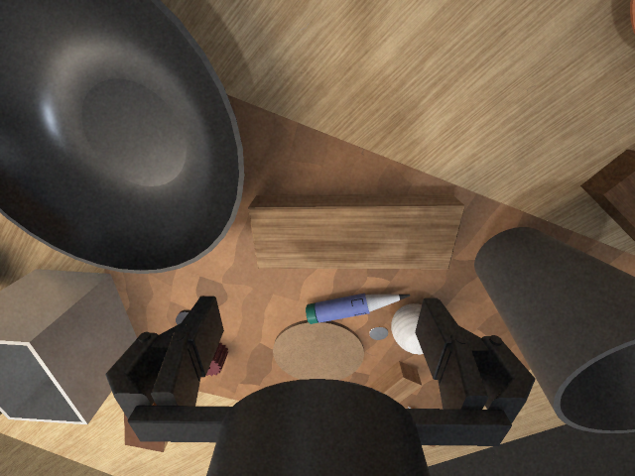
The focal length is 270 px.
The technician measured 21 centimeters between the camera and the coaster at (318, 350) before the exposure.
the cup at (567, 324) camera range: 10 centimeters
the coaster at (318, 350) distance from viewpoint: 21 centimeters
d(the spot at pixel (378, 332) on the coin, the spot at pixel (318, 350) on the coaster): 5 centimeters
